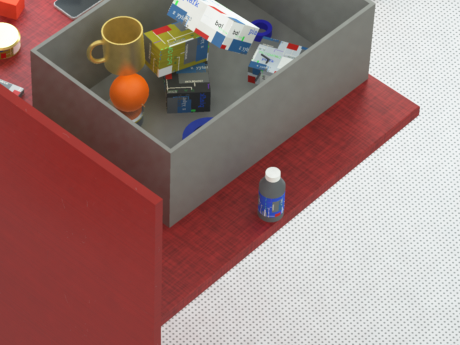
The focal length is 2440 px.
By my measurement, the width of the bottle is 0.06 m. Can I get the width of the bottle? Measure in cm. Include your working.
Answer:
Real span = 6.0 cm (from the question)
So the width is 6.0 cm.
